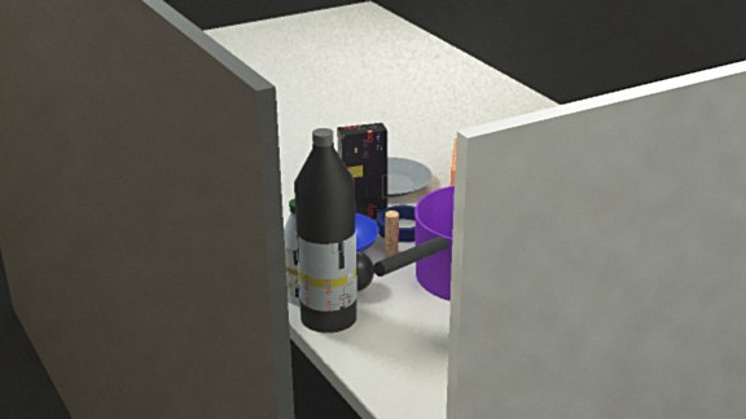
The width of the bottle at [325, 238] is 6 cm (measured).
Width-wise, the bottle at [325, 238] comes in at 6 cm.
